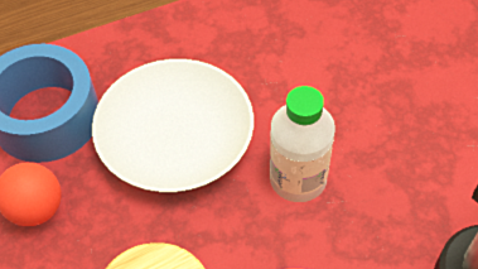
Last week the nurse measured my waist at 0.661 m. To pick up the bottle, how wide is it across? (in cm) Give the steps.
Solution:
Depth ≈ 59.4 cm
Edges: (270, 143), (332, 143)
Span in the image = 332 − 270 = 62 px
Focal length ≈ 710 px
Actual span = depth × span in the image ÷ focal length = 59.4 × 62 ÷ 710 = 5.2 cm
